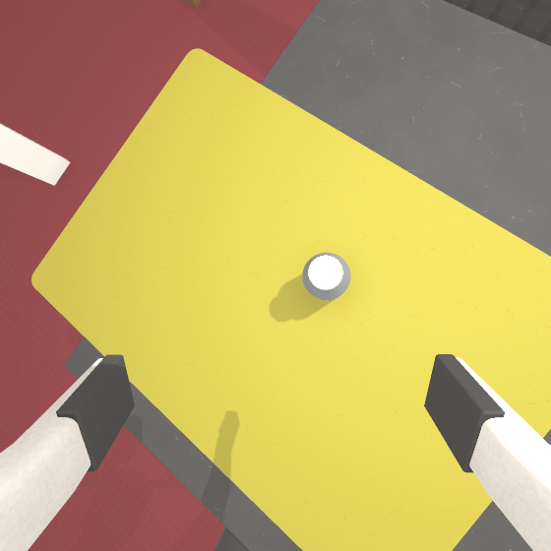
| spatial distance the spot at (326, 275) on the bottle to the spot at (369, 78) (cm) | 30 |
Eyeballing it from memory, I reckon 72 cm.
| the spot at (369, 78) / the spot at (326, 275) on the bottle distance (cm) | 30 |
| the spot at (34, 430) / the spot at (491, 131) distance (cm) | 47 |
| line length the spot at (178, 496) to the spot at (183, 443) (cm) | 109 |
